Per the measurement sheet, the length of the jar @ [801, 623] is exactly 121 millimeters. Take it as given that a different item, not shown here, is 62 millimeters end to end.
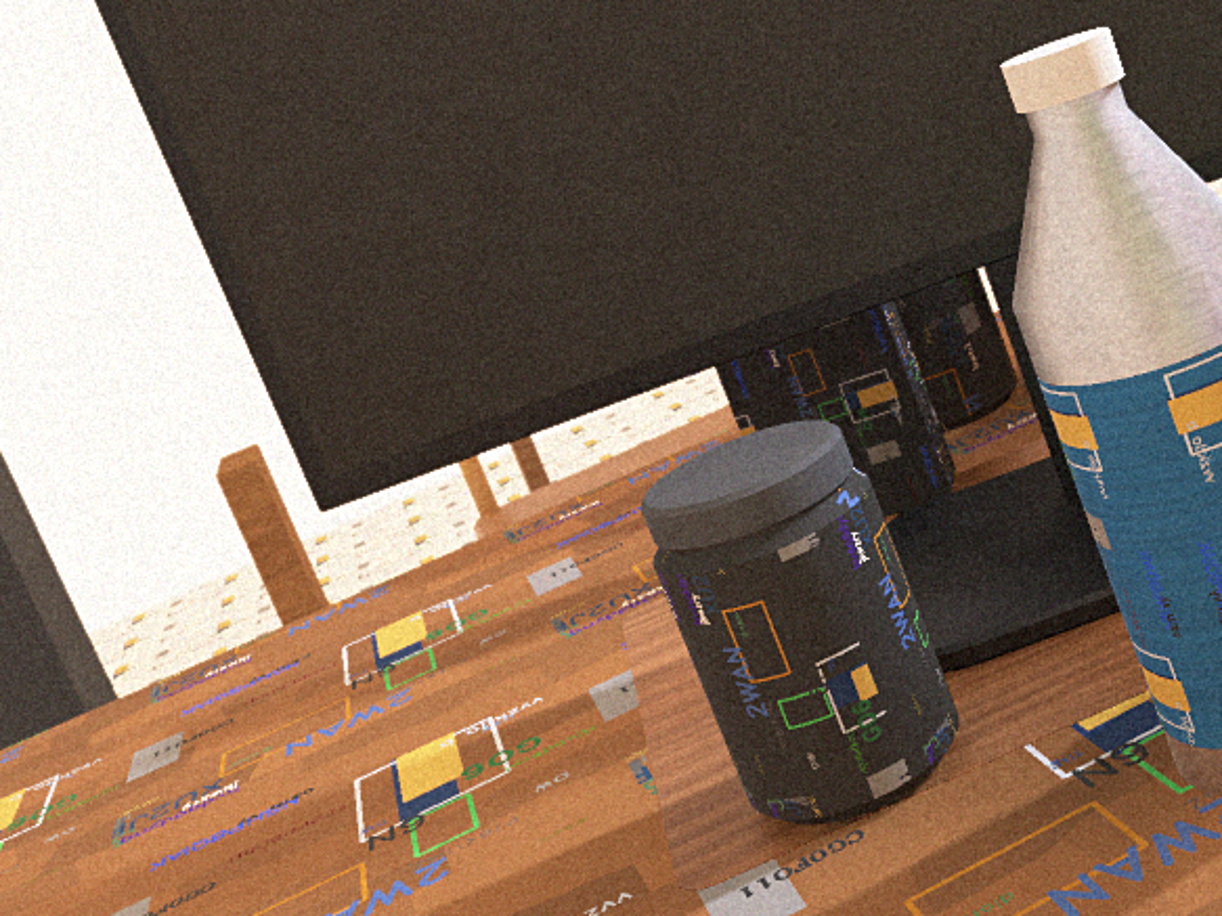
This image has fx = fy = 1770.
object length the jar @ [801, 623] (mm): 121
